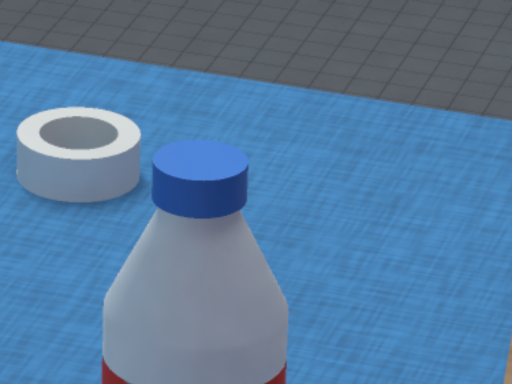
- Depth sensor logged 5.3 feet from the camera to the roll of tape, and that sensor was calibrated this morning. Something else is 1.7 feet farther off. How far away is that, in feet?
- Going by the figure you gave, it's 7 feet.
